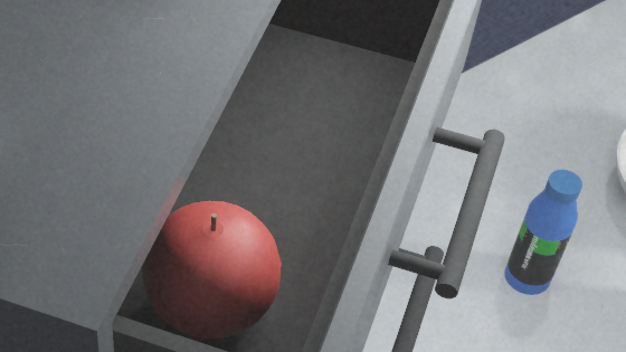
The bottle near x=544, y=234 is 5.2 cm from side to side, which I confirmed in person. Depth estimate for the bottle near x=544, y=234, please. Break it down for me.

Real span ≈ 5.2 cm (your figure)
Endpoints: (522, 222), (567, 240)
Span in the image = √((567 - 522)² + (240 - 222)²) = 48 px
Focal length ≈ 1170 px
Depth = focal length × real span / span in the image = 1170 × 5.2 / 48 = 126.8 cm
